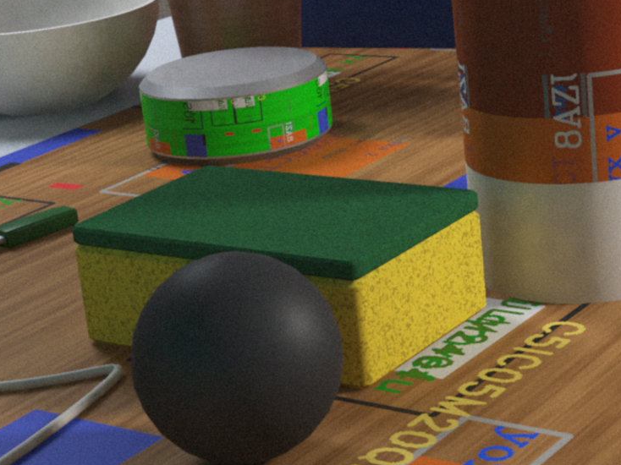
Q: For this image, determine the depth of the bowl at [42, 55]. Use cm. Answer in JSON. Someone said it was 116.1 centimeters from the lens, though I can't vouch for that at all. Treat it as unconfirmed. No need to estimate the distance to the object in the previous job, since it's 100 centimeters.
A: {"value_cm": 85.1}
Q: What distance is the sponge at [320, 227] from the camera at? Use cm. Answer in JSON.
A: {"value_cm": 53.1}
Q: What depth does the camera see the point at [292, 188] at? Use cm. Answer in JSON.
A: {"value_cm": 57.4}
